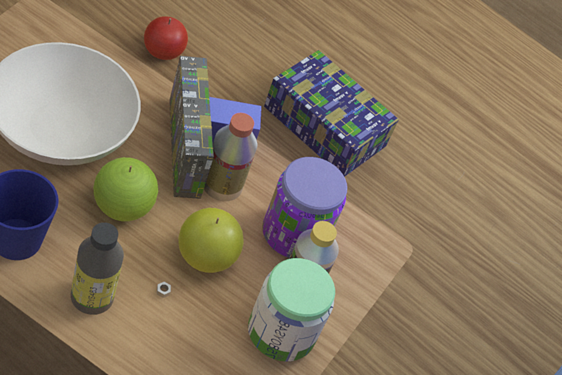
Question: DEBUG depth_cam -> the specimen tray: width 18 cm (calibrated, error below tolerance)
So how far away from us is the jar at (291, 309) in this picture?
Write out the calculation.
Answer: Actual size ≈ 8.4 cm
Opposite edges: (259, 293), (323, 326)
Size in the image = √((323 - 259)² + (326 - 293)²) = 72 px
Focal length ≈ 1200 px
Distance = focal length × actual size / size in the image = 1200 × 8.4 / 72 = 140.0 cm
